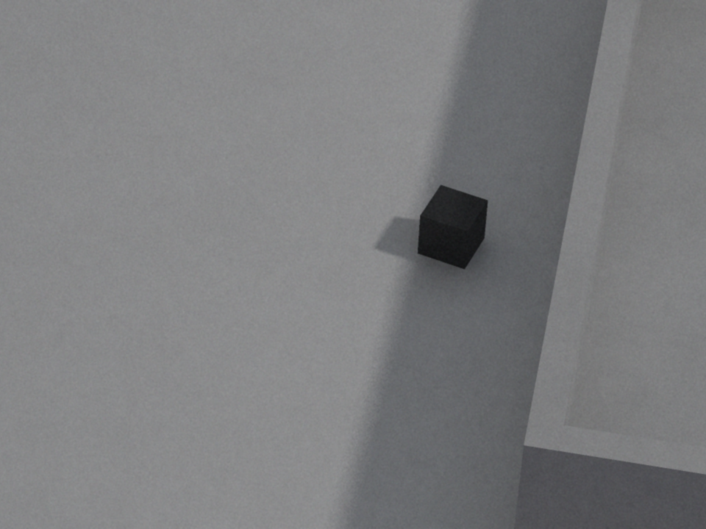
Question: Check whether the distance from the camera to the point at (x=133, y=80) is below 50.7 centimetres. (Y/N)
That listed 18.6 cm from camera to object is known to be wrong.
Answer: N

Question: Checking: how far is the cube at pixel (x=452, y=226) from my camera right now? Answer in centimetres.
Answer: 100.6 centimetres

